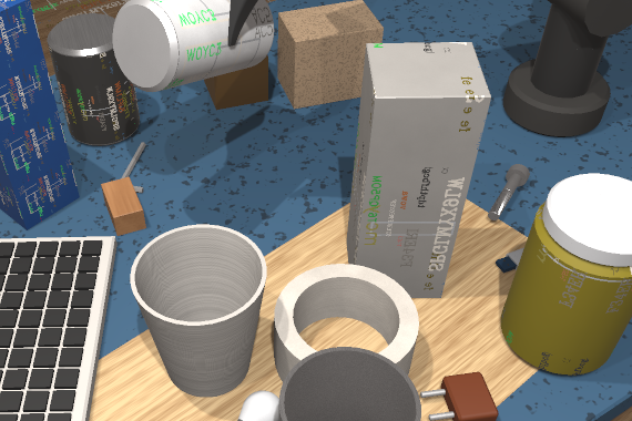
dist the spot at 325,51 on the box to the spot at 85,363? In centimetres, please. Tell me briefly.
About 40 centimeters.
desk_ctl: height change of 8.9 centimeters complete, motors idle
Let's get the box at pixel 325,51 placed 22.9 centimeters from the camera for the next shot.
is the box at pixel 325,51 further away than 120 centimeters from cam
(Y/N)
N
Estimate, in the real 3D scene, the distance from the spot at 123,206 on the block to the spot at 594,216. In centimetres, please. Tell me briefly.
37.8 centimeters
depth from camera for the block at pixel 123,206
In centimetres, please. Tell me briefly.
Maybe 65.1 centimeters.
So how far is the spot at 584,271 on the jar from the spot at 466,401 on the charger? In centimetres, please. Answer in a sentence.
I'd say 12 centimeters.
